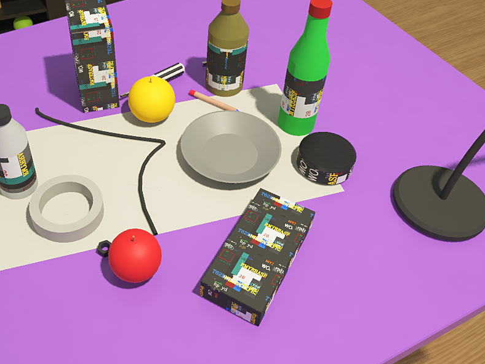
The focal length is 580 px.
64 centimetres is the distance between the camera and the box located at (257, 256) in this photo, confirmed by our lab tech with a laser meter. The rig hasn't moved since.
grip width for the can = 7.1 centimetres
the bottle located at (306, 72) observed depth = 73.4 centimetres
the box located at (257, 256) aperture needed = 7.3 centimetres
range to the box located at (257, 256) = 64 centimetres
